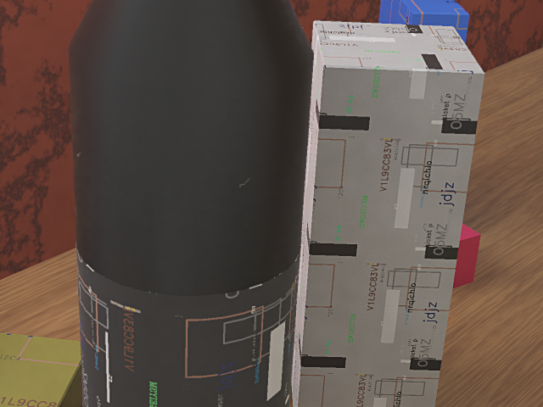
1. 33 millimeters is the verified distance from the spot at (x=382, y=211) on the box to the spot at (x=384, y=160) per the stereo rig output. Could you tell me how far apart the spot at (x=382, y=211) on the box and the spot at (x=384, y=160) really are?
33 millimeters.
